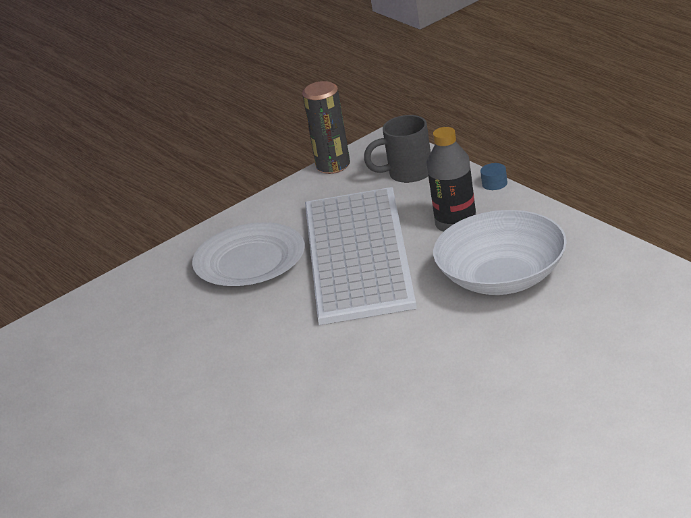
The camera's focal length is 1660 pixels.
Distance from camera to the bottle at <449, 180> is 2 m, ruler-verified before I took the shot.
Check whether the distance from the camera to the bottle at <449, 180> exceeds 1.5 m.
Yep
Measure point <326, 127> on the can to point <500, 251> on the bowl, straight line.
Approx. 0.32 m
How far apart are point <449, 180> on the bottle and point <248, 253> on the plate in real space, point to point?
Approx. 0.27 m
